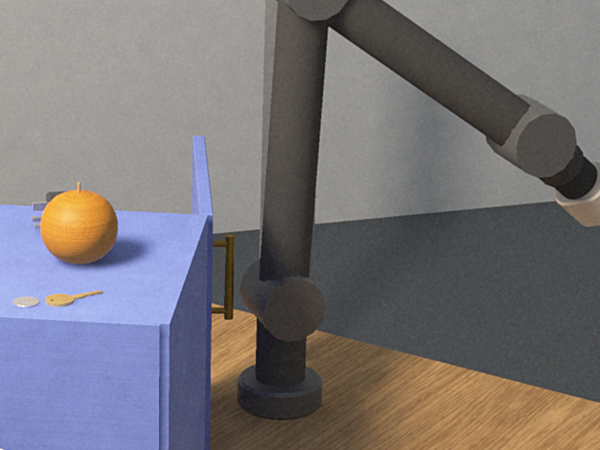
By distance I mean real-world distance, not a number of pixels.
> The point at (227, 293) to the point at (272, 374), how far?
about 0.11 metres
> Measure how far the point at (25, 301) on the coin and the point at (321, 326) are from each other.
about 2.95 metres
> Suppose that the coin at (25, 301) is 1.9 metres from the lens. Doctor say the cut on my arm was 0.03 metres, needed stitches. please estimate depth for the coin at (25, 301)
1.9 metres
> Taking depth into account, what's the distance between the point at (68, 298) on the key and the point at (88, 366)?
about 0.07 metres
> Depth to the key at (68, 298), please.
about 1.91 metres
